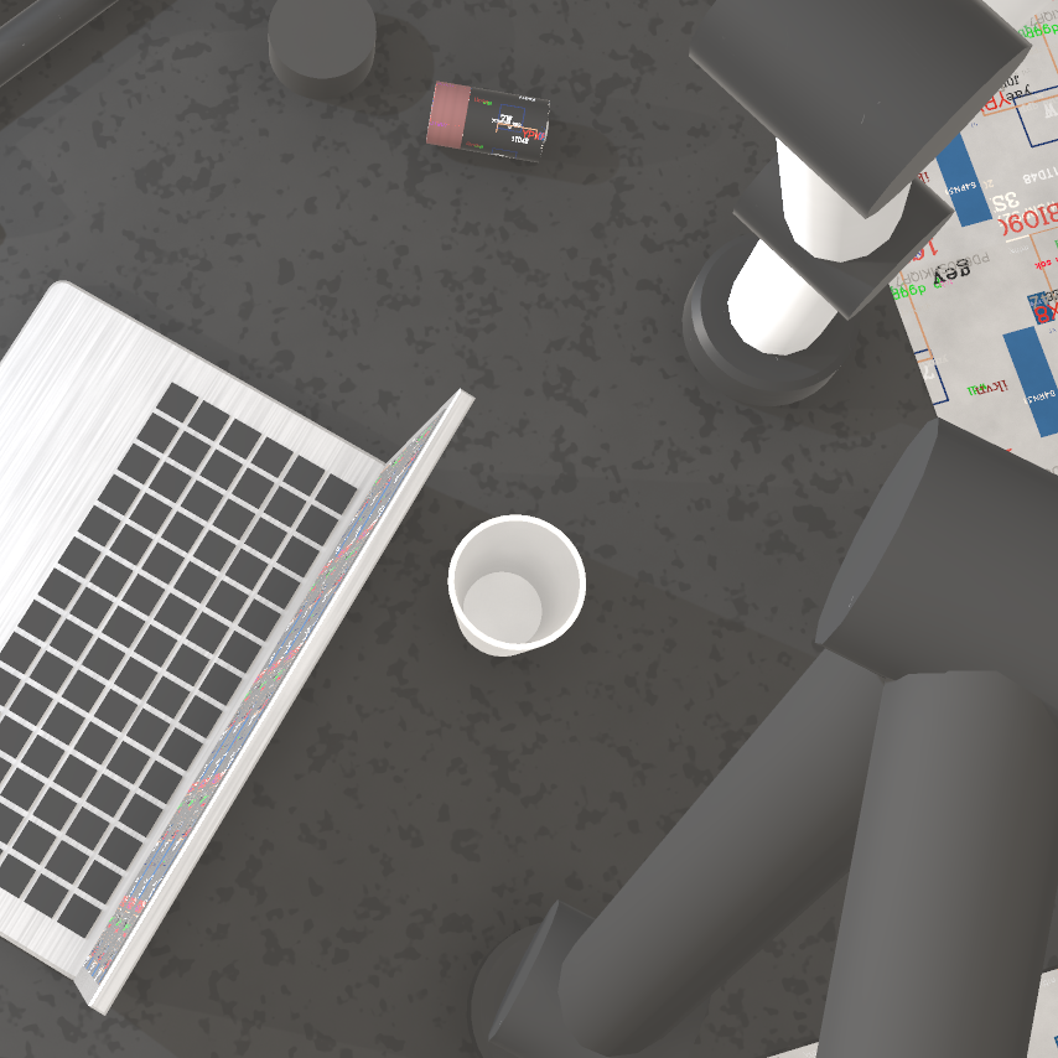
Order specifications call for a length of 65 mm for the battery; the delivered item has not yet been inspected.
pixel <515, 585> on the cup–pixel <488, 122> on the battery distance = 243 mm.
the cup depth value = 1124 mm.
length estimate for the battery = 61 mm.
